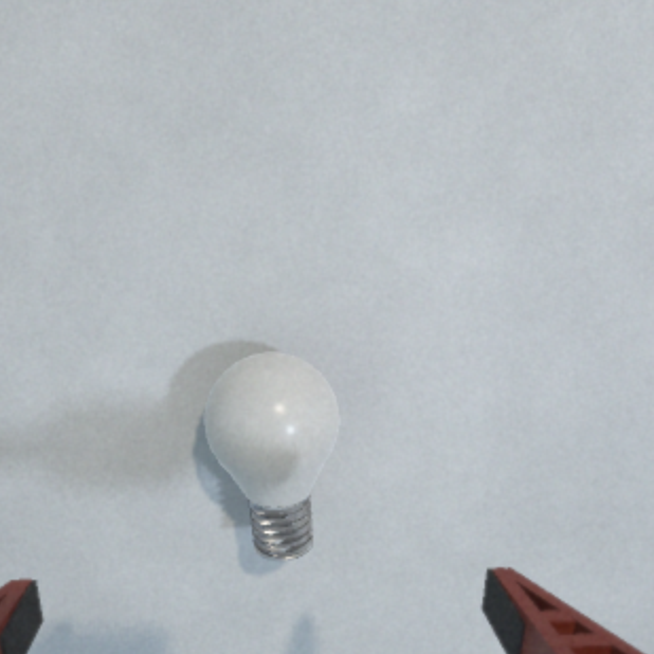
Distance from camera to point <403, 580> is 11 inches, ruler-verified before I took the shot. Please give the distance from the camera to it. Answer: 11 inches
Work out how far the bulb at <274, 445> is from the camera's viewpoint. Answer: about 7.9 inches
